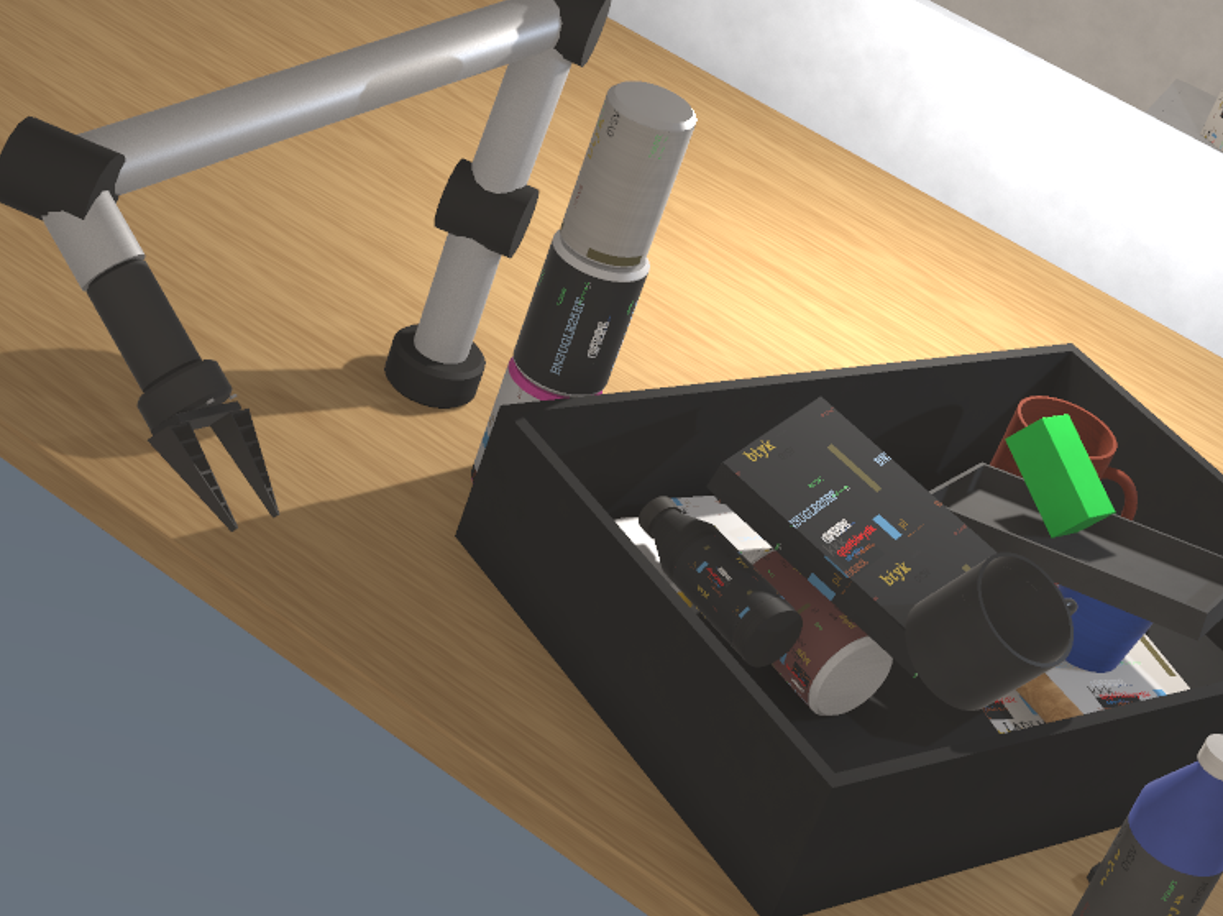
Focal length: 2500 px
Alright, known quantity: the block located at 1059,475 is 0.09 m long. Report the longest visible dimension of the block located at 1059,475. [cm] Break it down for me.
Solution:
Real size ≈ 9.0 cm (given)
No estimate is needed, so the answer is 9.0 cm.
